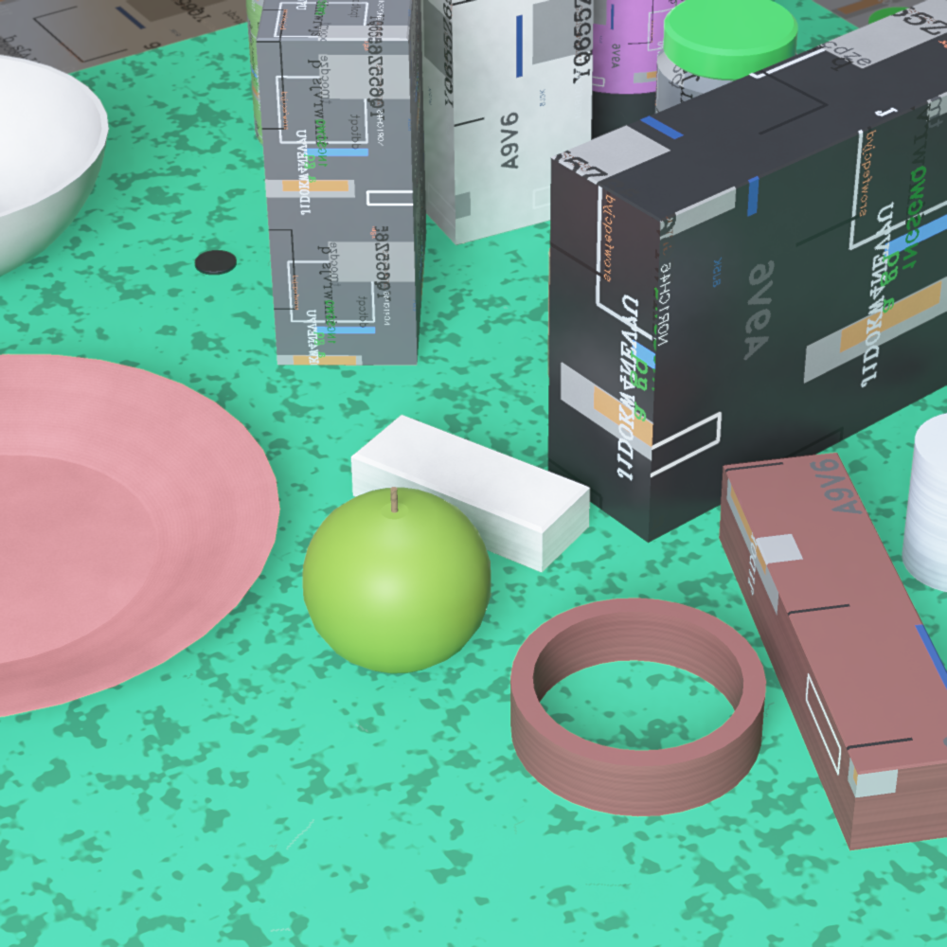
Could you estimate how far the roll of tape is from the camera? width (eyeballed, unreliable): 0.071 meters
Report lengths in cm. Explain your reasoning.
True size ≈ 9.0 cm
Endpoints: (510, 706), (763, 706)
Size in pixels = 763 − 510 = 253 px
Focal length ≈ 2570 px
Depth = focal length × true size / size in pixels = 2570 × 9.0 / 253 = 91.4 cm
